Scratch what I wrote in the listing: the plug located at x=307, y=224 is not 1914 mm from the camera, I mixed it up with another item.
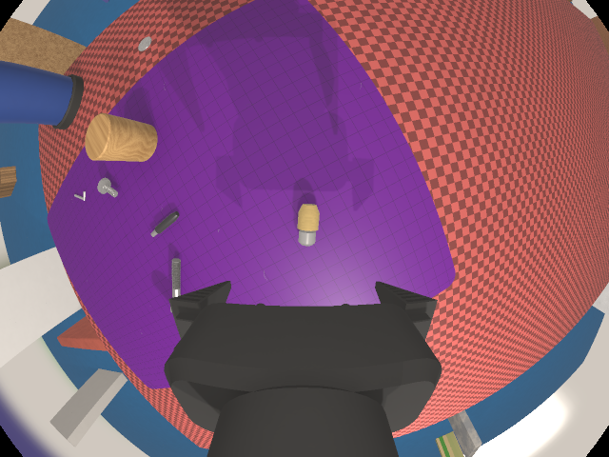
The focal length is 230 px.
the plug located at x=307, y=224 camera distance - 184 mm.
